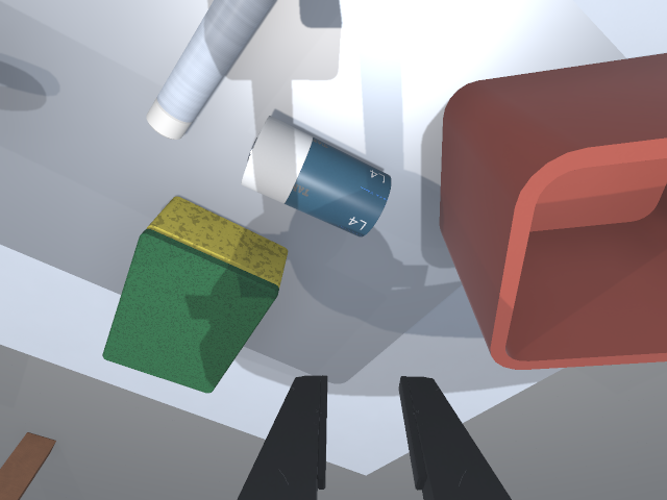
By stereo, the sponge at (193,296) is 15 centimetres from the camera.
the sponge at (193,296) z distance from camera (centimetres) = 15
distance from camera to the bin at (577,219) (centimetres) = 16
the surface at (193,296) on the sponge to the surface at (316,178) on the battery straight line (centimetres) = 8
